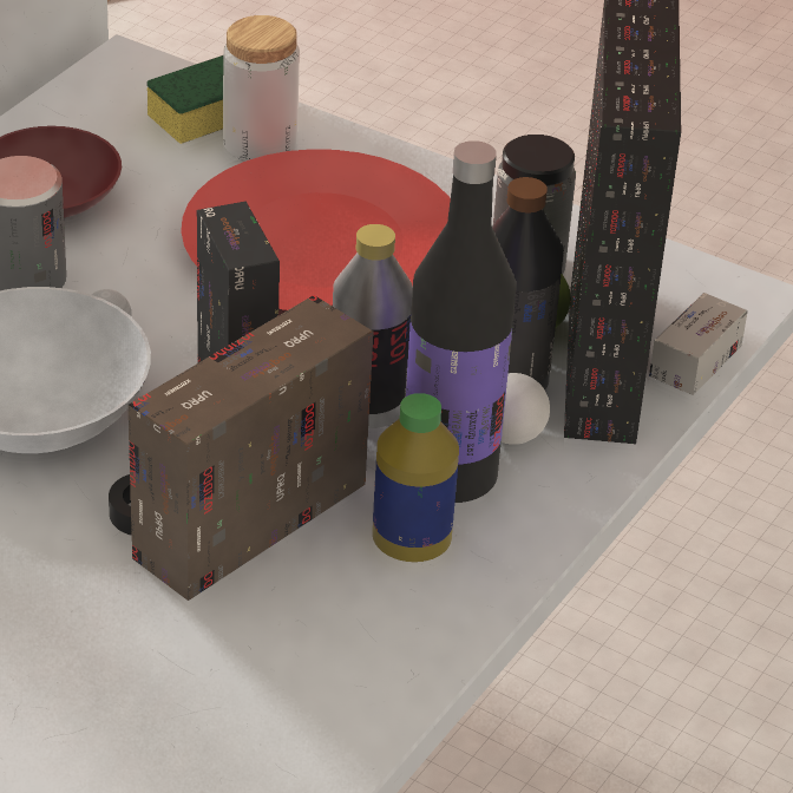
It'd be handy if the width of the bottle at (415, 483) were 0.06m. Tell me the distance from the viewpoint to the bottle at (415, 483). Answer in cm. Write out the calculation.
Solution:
Physical size ≈ 6.0 cm
Endpoints: (375, 474), (456, 480)
Apparent size = sqrt((456 - 375)^2 + (480 - 474)^2) = 81 px
Focal length ≈ 2410 px
Distance from the camera = focal length * physical size / apparent size = 2410 * 6.0 / 81 = 178.5 cm
